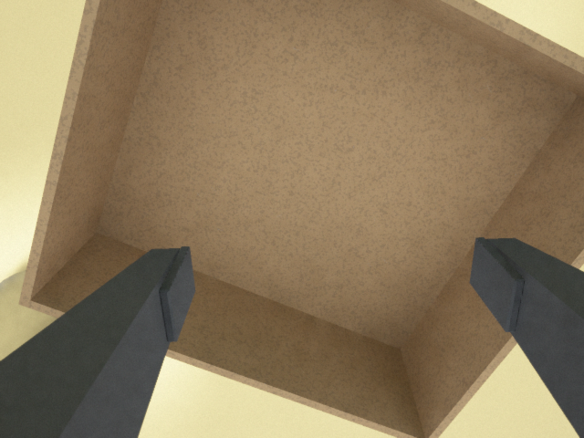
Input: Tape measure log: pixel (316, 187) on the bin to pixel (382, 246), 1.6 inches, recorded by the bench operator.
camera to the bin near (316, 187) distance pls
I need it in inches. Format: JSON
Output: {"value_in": 7.4}
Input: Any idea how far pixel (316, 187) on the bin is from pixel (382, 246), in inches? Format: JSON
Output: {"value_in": 1.6}
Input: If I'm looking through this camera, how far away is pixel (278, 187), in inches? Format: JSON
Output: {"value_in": 7.4}
